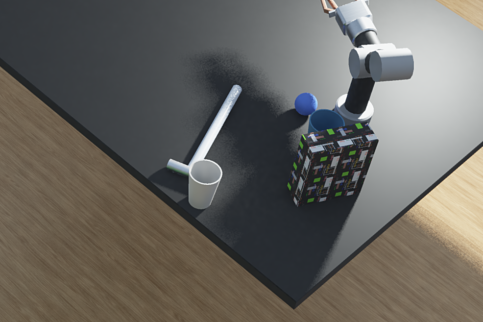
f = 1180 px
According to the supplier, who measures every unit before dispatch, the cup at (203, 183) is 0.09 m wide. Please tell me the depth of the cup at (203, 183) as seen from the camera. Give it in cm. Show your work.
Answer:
Physical size = 9.0 cm (as stated)
Endpoints: (188, 178), (216, 189)
Size in the image = √((216 - 188)² + (189 - 178)²) = 30 px
Depth = focal length · physical size / size in the image = 1180 · 9.0 / 30 = 354.0 cm
